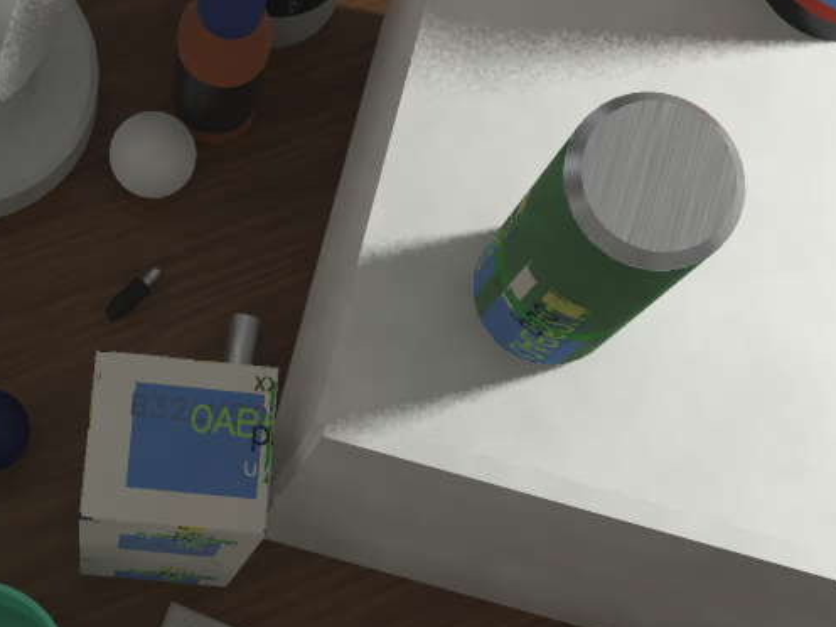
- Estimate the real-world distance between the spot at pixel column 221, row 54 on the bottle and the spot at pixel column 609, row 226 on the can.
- ~0.357 m
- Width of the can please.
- ~0.05 m
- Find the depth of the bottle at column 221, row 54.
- ~0.839 m
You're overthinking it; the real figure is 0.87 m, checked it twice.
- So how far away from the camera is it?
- 0.87 m
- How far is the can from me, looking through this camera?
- ~0.537 m
